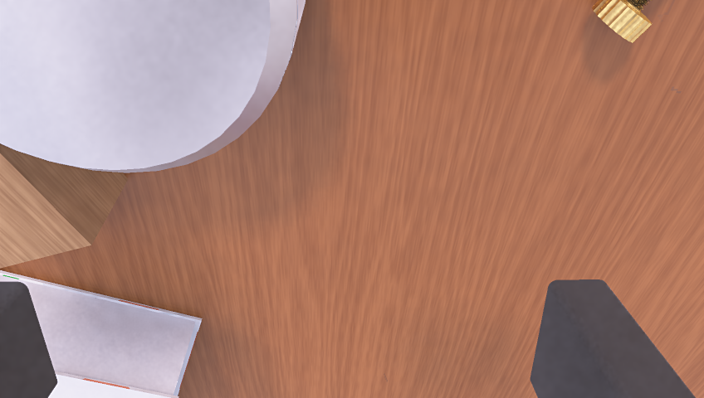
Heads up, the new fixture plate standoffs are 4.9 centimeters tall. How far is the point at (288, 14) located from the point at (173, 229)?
10.6 centimeters.
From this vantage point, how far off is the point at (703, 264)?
17.7 centimeters.
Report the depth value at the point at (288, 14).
9.1 centimeters.
